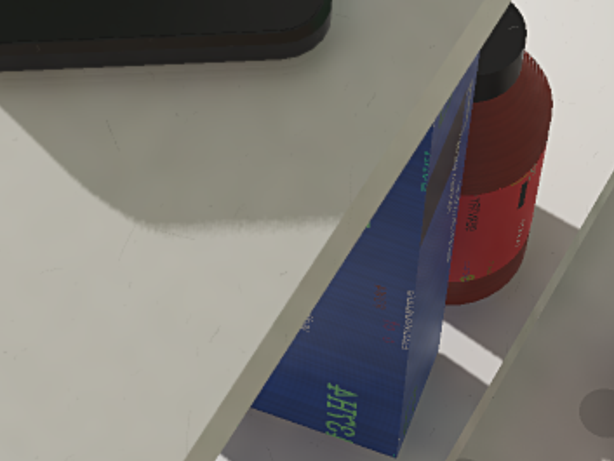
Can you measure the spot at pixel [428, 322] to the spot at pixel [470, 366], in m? 0.054
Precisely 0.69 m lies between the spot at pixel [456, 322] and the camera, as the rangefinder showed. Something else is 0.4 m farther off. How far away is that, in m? 1.09
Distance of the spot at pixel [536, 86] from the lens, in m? 0.629
